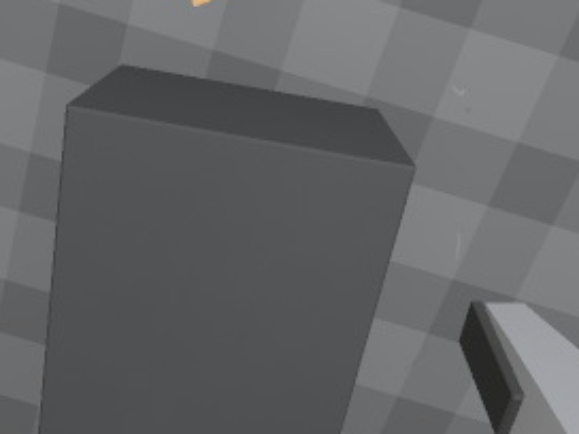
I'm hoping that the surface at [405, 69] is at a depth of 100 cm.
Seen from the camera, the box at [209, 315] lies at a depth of 19 cm.
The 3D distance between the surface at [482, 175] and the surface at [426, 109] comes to 3 cm.
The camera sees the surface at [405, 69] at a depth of 24 cm.
